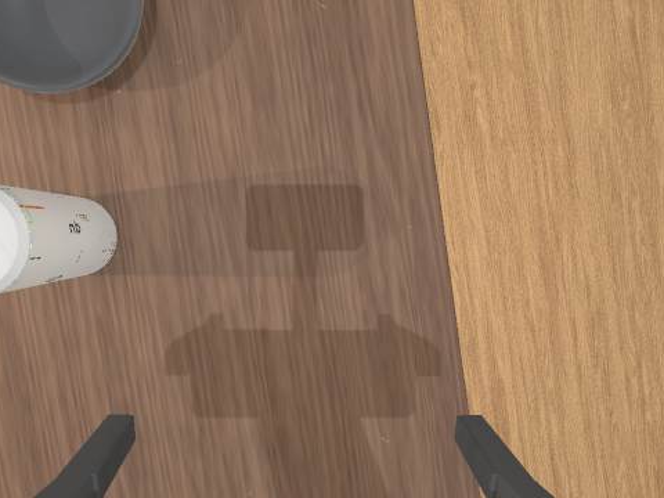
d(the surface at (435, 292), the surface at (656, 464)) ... 1.567 metres
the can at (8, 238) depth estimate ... 0.215 metres
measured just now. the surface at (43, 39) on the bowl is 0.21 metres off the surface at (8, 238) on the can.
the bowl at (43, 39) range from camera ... 0.326 metres
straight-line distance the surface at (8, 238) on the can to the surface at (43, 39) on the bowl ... 0.21 metres
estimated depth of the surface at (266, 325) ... 0.359 metres
